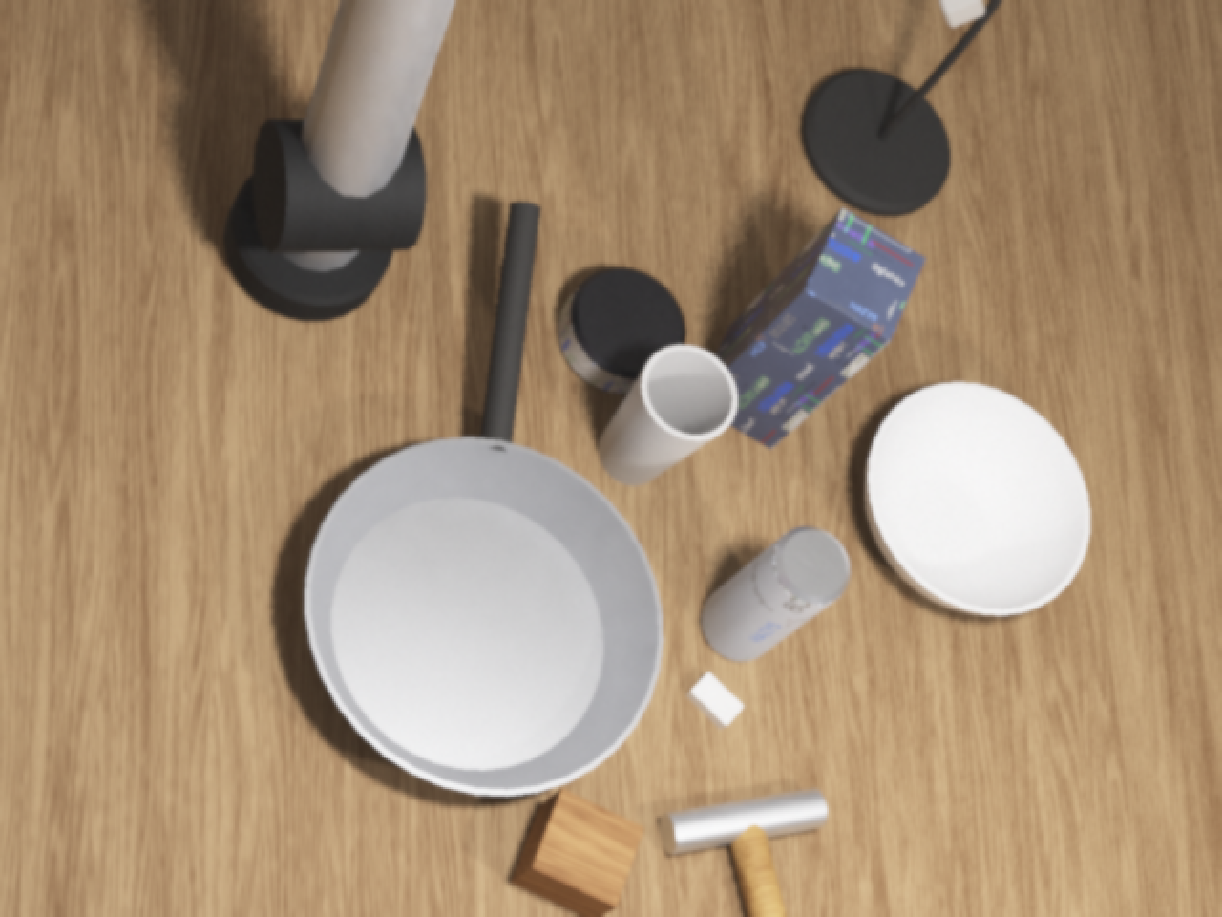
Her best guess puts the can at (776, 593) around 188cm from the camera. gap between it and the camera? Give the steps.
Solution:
Physical span ≈ 5.2 cm
Edge pixels: (750, 562), (798, 626)
Span in pixels = √((798 − 750)² + (626 − 562)²) = 80 px
Focal length ≈ 2620 px
Depth = focal length × physical span / span in pixels = 2620 × 5.2 / 80 = 170.3 cm
